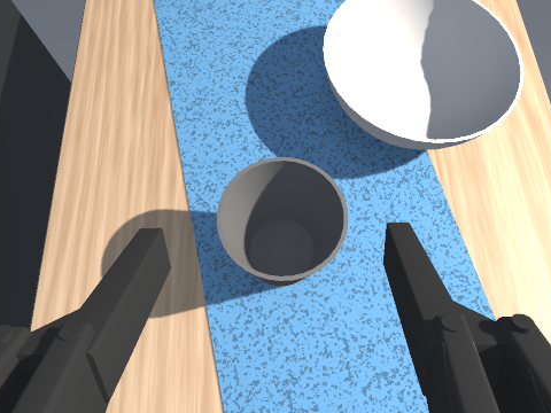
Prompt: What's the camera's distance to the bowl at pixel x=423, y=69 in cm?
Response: 43.3

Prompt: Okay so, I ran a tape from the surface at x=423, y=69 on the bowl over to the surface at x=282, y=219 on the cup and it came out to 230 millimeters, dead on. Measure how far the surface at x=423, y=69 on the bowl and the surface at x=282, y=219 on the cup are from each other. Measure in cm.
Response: 23

